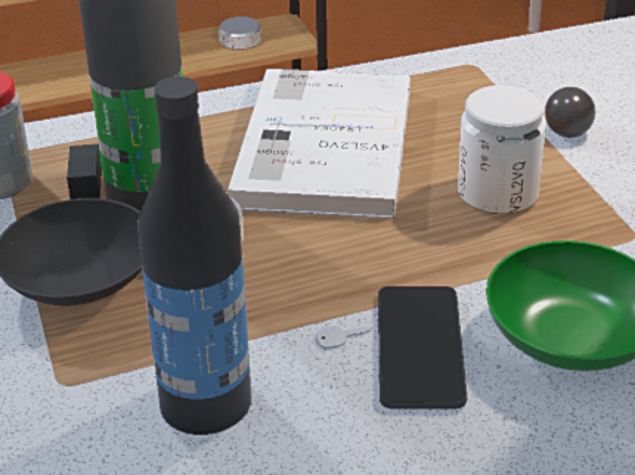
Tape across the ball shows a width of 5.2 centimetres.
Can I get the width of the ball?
The width of the ball is 5.2 centimetres.
